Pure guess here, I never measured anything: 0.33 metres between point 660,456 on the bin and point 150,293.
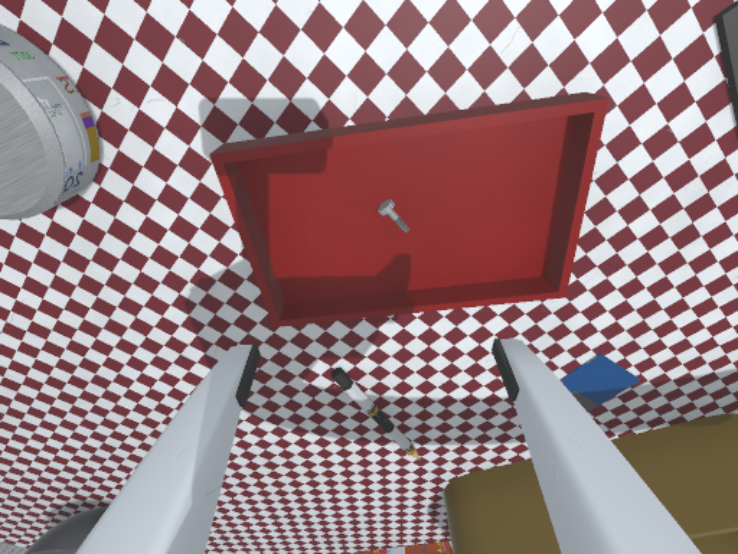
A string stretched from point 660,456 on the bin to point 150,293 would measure 0.44 metres.
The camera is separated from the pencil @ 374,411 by 0.3 metres.
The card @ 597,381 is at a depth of 0.29 metres.
